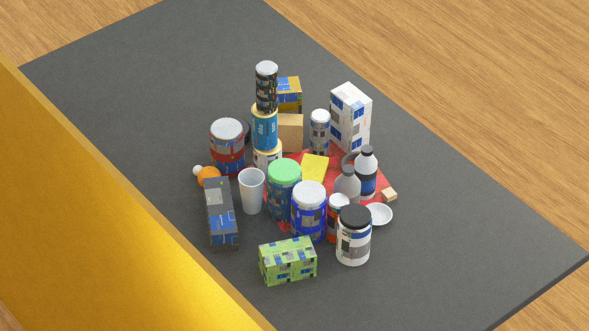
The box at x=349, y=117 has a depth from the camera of 2.99 m.
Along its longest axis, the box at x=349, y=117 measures 0.19 m.
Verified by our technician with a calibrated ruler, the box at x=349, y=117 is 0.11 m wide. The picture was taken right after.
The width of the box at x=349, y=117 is 0.11 m.
